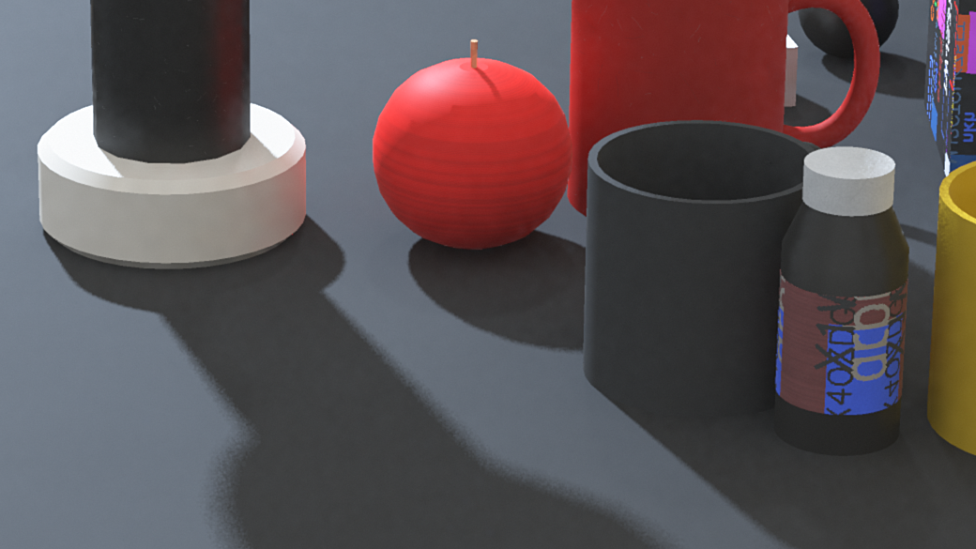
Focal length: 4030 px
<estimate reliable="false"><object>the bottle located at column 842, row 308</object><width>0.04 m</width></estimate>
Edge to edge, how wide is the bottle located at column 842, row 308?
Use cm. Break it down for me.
Depth ≈ 133.6 cm
Opposite edges: (779, 298), (905, 304)
Size in the image = √((905 - 779)² + (304 - 298)²) = 126 px
Actual size = depth · size in the image / focal length = 133.6 · 126 / 4030 = 4.2 cm
